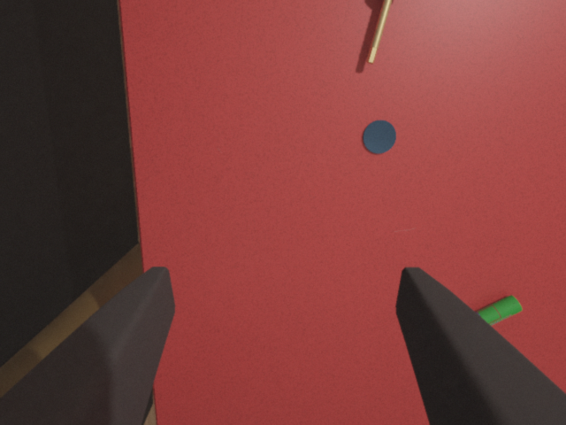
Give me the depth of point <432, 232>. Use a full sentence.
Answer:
The z-distance from the camera to point <432, 232> is 31 centimeters.
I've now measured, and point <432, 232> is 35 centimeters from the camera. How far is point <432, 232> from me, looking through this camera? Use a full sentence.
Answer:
Seen from the camera, point <432, 232> lies at a depth of 35 centimeters.
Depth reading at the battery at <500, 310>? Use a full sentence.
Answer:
The camera sees the battery at <500, 310> at a depth of 35 centimeters.
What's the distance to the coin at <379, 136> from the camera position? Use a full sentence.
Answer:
The depth of the coin at <379, 136> is 33 centimeters.
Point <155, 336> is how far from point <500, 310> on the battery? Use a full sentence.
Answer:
The 3D distance between point <500, 310> on the battery and point <155, 336> comes to 34 centimeters.
